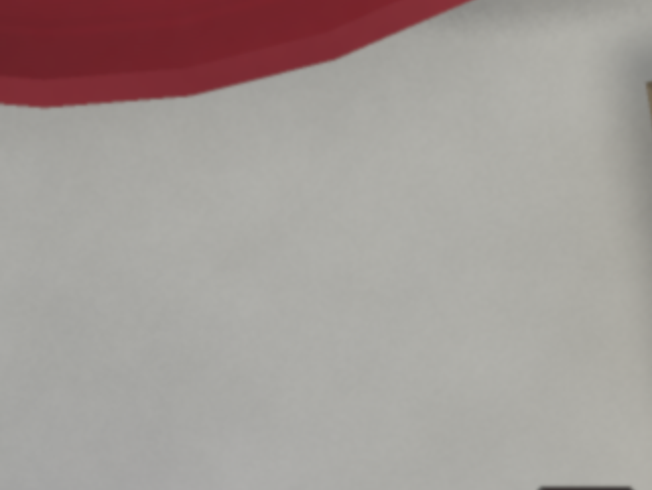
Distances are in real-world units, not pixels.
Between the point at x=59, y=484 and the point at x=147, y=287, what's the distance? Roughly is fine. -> 0.04m
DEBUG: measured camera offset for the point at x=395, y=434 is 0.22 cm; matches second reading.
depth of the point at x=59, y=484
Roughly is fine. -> 0.22m
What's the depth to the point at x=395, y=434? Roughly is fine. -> That 0.22 cm doesn't fit this picture. I'd estimate 0.22m.
